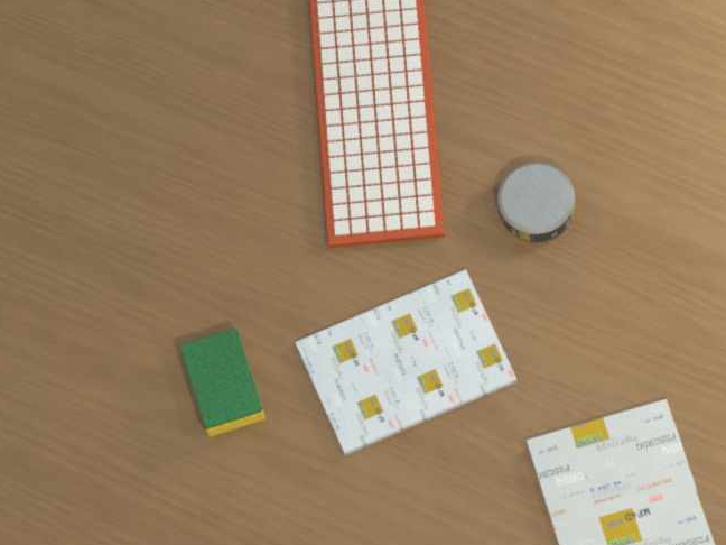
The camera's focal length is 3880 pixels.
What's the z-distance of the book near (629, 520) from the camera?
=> Somewhere near 4.17m.
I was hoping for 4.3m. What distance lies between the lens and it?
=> Estimated at 4.17m.
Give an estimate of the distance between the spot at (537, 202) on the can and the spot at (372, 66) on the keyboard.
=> About 0.26m.
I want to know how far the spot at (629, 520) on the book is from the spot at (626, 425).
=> 0.11m or so.
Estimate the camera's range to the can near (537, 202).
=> 4.28m from the camera.
